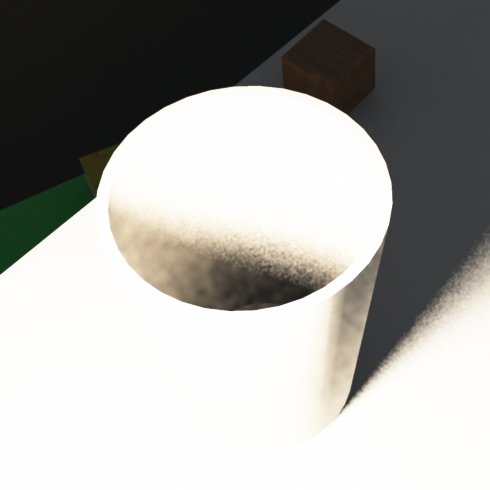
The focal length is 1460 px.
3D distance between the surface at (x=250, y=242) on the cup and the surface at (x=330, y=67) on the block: 3.3in
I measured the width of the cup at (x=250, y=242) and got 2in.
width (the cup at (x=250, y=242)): 2in
